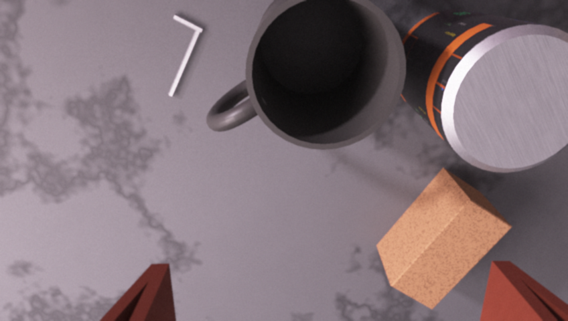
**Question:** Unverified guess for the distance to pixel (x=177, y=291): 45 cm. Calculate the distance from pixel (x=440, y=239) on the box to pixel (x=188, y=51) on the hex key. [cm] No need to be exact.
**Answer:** 21 cm.

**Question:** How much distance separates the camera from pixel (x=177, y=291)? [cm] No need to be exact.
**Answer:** 39 cm.

